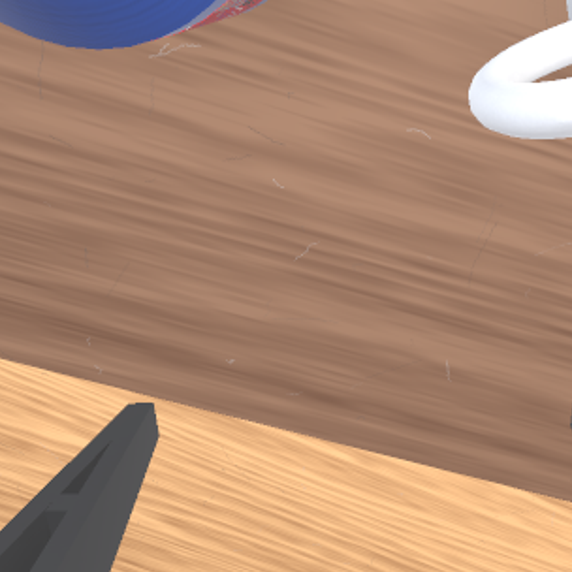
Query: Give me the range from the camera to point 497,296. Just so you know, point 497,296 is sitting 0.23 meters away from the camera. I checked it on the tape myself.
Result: The depth is 0.23 meters.
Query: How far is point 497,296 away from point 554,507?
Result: It comes to 0.105 meters.
